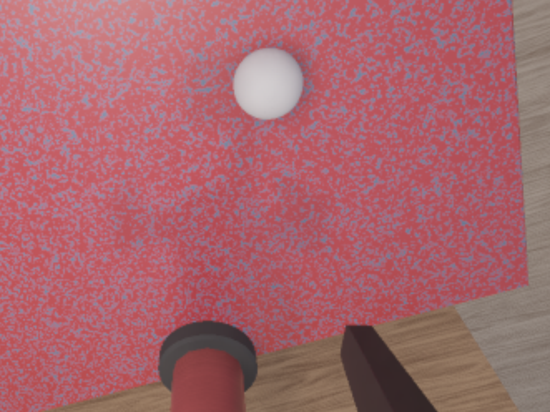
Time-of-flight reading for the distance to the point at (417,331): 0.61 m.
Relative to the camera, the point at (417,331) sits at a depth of 0.61 m.
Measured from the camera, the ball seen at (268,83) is 0.23 m away.
